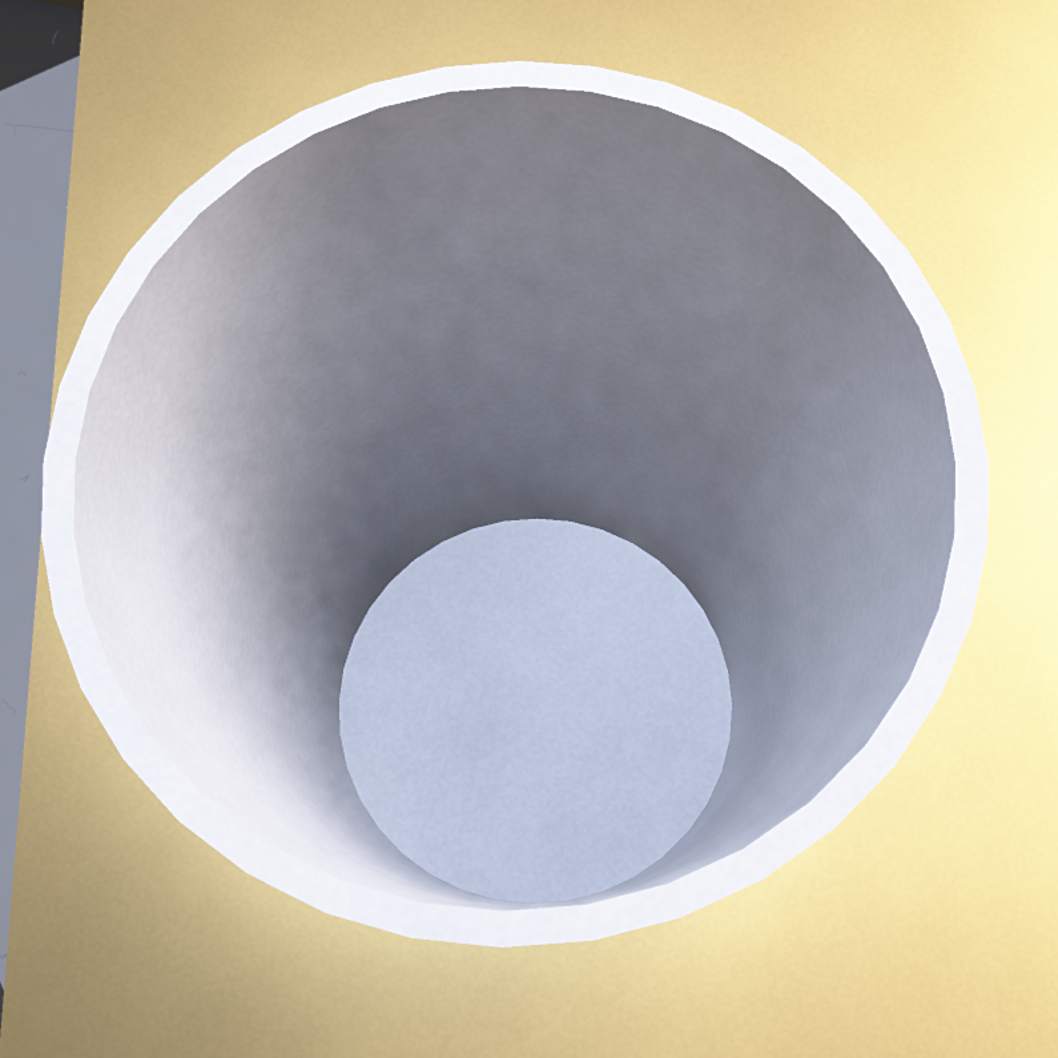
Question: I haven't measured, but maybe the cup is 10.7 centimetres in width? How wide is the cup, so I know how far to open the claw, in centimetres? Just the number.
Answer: 8.8

